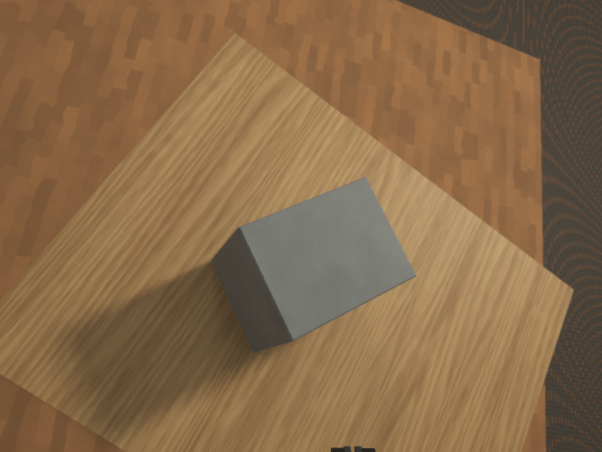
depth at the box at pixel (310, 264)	30.7 centimeters
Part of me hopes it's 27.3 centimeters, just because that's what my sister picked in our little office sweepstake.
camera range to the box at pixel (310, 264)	30.7 centimeters
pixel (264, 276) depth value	29.6 centimeters
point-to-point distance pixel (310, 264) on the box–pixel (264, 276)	2.8 centimeters
